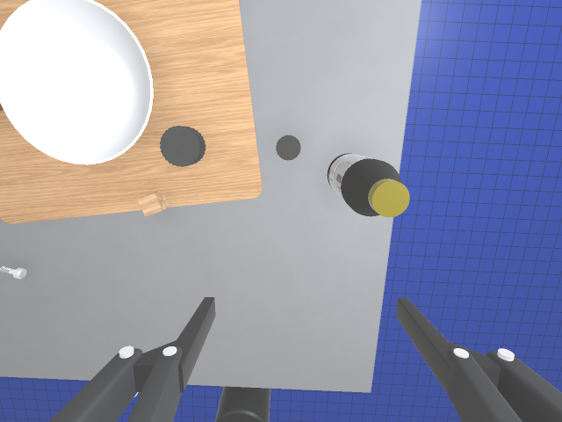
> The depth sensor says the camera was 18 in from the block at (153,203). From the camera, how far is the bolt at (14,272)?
19.8 in
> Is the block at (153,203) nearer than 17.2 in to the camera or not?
No
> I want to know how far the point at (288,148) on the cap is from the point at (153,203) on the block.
8.5 in
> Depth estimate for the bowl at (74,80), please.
17.4 in
